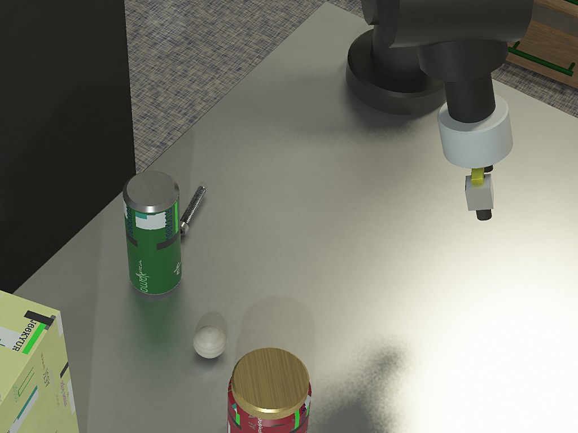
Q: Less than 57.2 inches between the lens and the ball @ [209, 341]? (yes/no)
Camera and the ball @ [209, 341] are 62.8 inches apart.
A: no
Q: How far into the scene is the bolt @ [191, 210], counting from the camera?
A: around 69.9 inches
